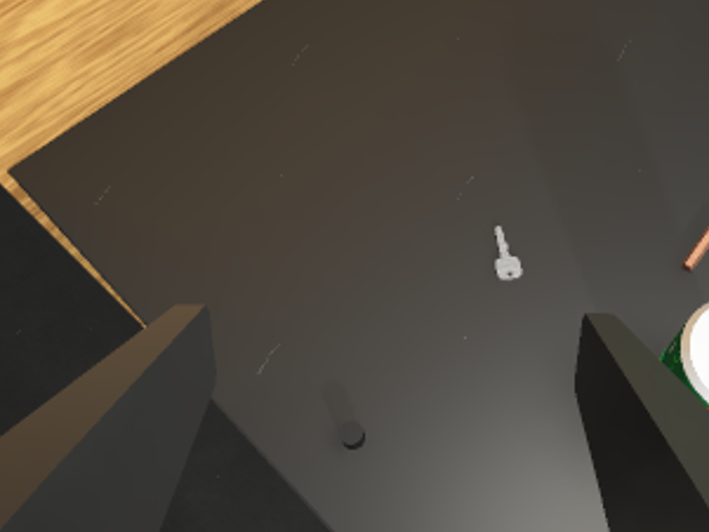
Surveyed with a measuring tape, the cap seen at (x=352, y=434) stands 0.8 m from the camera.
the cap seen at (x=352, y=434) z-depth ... 0.8 m.
